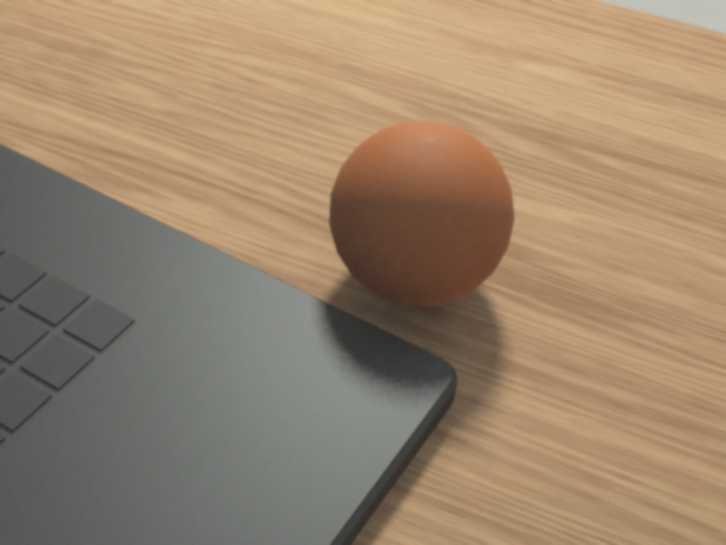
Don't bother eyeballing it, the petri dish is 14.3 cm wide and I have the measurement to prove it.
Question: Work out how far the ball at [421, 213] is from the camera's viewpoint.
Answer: 33.4 cm.

